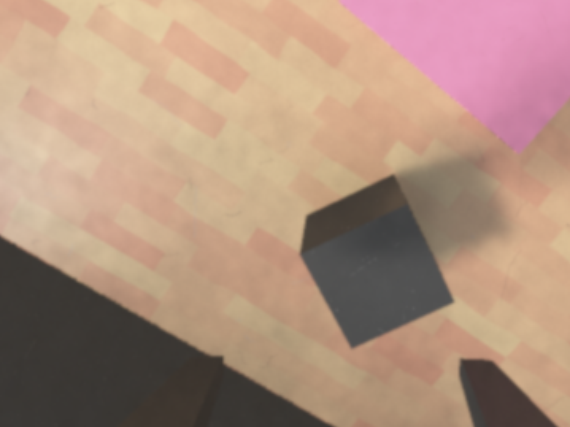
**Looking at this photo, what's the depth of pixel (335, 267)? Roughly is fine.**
19 cm

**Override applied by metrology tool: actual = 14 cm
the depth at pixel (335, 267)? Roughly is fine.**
14 cm

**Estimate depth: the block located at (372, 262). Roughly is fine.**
14 cm

